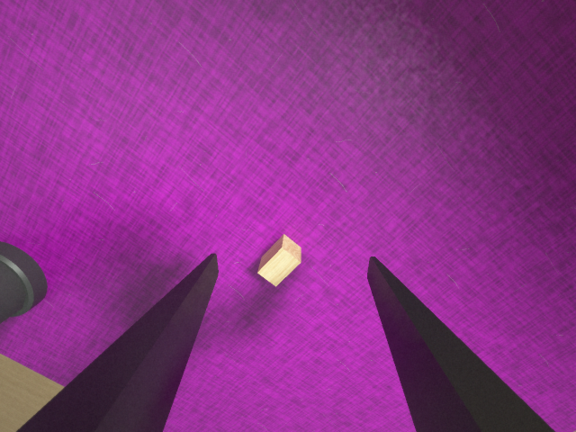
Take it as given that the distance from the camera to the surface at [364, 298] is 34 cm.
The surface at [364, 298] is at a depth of 34 cm.
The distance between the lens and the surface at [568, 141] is 26.2 cm.
